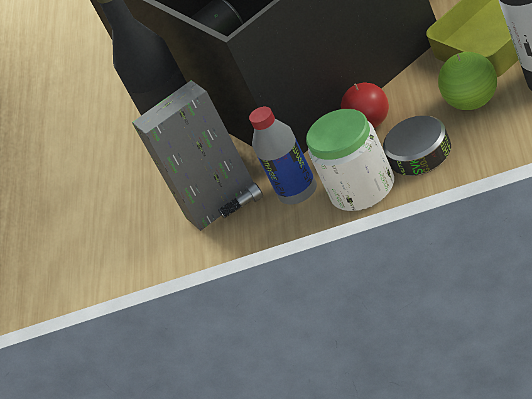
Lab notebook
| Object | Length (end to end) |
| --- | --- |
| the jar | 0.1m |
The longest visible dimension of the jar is 0.1m.
